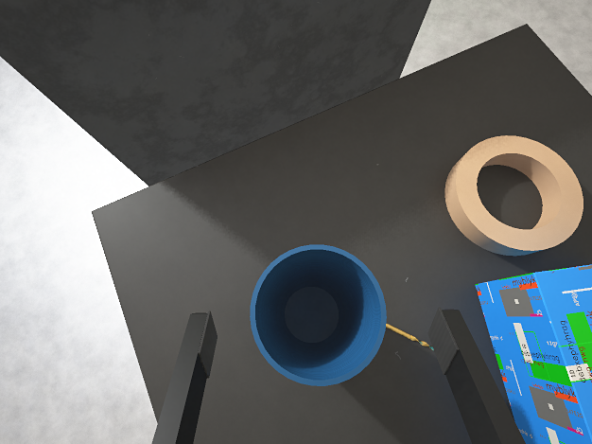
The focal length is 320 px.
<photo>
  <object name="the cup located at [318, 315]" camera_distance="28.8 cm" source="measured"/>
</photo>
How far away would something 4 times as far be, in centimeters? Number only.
115.2

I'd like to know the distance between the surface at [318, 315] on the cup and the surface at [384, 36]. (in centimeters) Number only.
48.7

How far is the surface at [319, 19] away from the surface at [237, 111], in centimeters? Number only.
18.6

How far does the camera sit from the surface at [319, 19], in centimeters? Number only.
44.9

